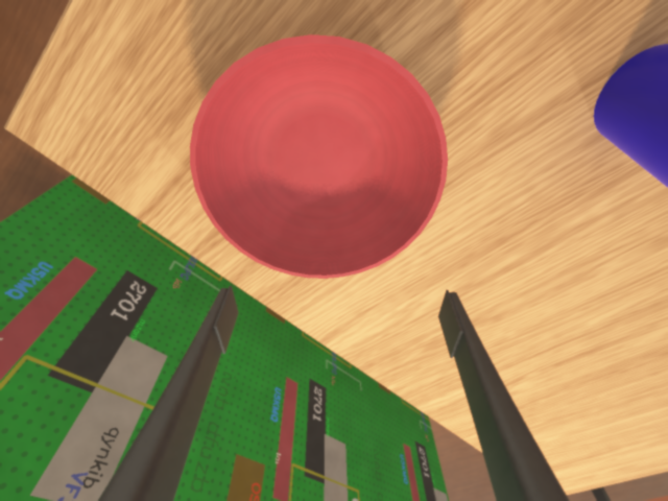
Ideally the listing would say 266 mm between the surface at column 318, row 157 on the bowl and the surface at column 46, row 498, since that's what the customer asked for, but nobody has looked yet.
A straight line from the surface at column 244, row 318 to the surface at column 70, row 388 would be 263 mm long.
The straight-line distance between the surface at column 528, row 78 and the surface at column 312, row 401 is 560 mm.
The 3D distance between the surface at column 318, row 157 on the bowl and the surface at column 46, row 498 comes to 361 mm.
